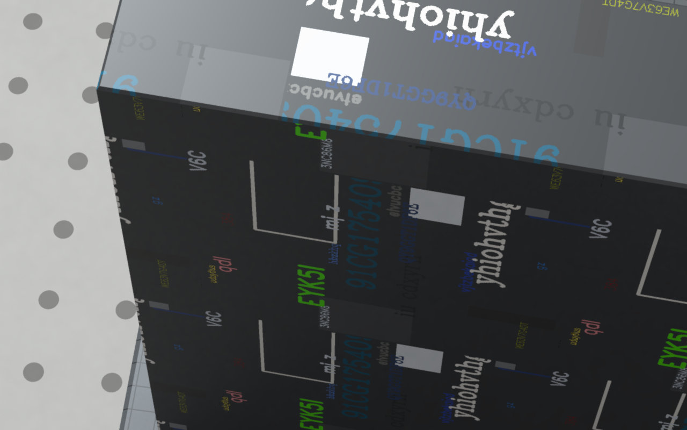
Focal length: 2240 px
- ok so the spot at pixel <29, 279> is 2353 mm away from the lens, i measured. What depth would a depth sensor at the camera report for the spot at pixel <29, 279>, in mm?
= 2353
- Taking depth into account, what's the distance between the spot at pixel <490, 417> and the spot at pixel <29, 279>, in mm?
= 1424
